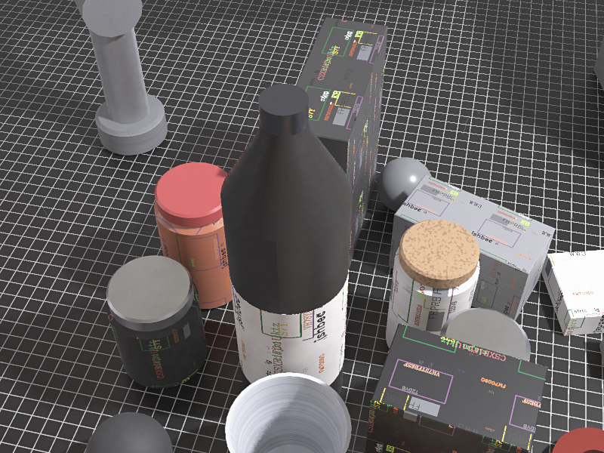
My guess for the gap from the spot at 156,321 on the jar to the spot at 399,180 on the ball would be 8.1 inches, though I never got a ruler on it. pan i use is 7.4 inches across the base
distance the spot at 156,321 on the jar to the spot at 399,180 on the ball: 11.6 inches
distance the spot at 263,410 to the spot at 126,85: 15.7 inches
